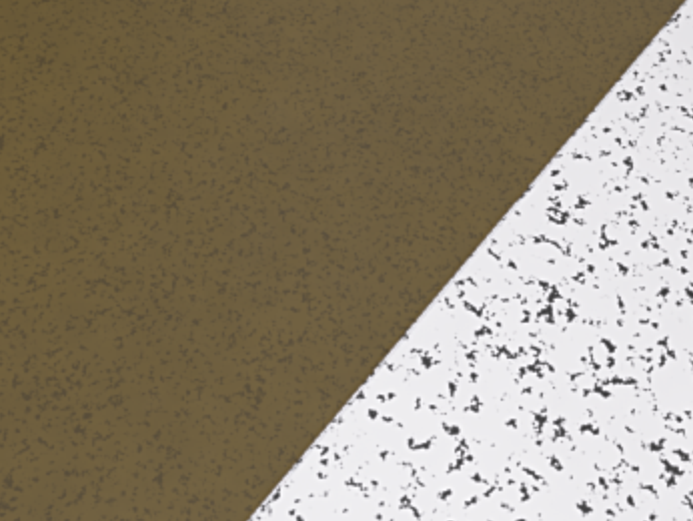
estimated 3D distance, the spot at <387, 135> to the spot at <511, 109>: 24.6 centimeters
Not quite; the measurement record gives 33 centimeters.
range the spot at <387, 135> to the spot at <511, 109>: 33 centimeters
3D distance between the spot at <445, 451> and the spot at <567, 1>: 232.6 centimeters
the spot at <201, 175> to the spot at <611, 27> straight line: 119.6 centimeters
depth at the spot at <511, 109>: 228 centimeters
